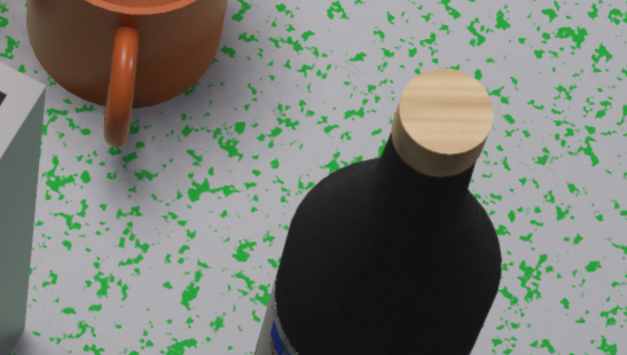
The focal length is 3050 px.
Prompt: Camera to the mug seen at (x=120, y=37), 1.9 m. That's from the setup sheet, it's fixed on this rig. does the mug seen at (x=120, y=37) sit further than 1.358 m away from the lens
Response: Yep

